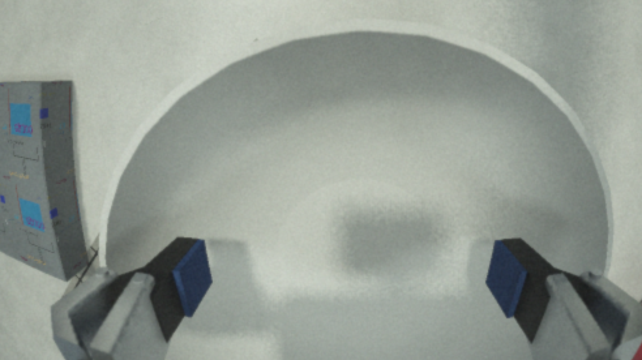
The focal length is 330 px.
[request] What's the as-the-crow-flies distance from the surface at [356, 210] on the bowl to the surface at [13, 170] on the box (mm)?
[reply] 191
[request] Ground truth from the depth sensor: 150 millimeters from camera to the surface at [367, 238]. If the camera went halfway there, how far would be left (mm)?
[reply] 75
